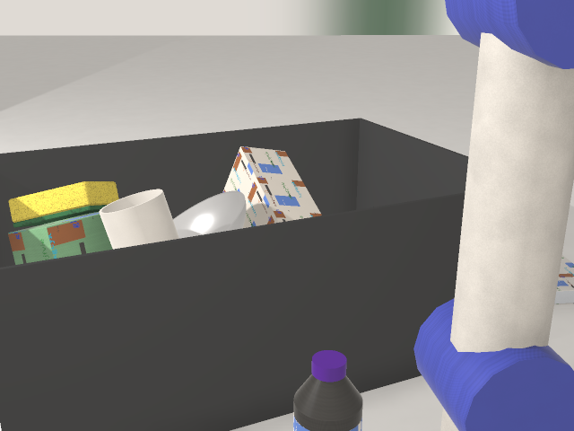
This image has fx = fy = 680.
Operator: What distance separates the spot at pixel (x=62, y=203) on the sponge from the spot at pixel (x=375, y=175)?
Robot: 0.504 m.
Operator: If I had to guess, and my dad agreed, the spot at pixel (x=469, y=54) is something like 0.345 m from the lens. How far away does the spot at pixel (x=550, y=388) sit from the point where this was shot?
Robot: 0.412 m.
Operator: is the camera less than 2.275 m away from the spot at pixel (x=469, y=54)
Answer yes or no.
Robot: No.
